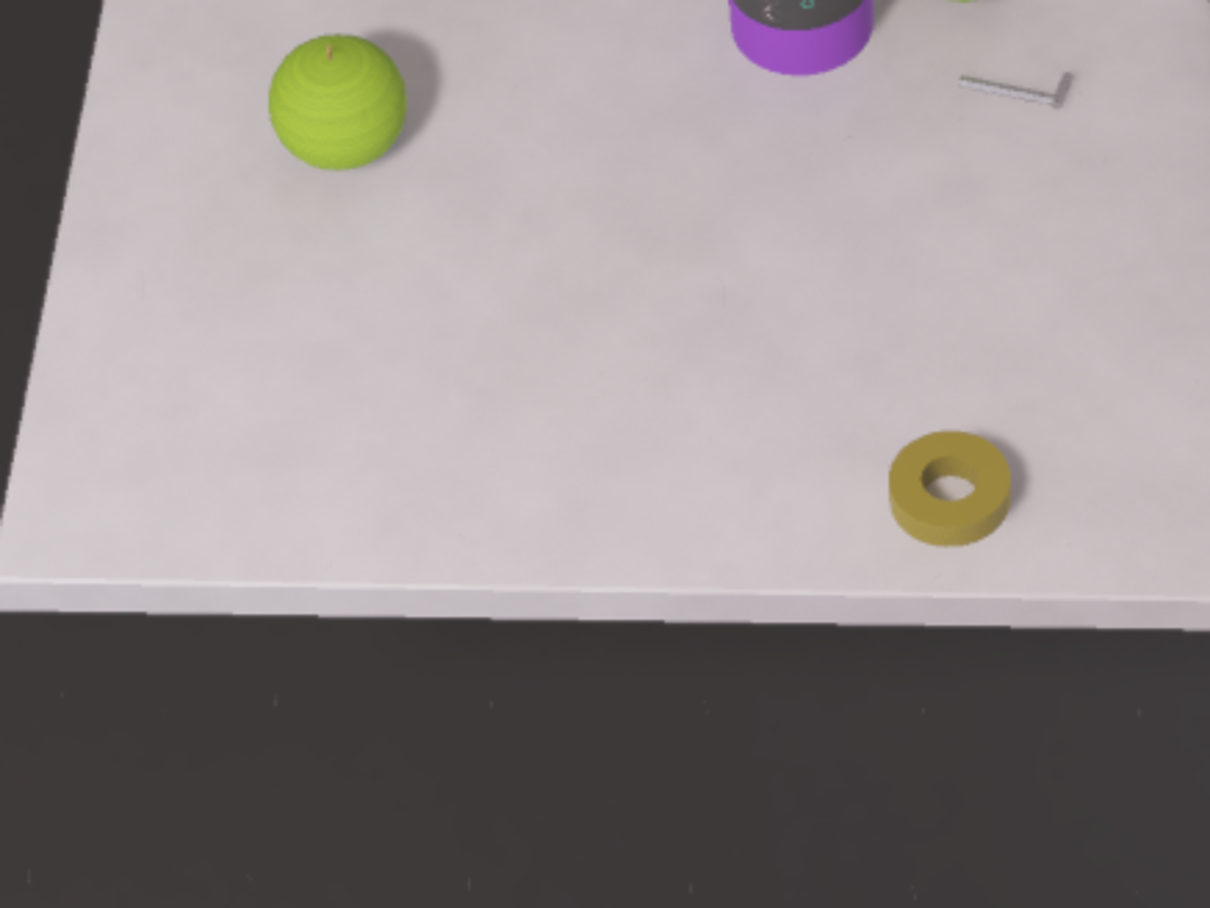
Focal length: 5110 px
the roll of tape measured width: 7 centimetres
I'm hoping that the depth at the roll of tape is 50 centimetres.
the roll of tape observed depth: 289 centimetres
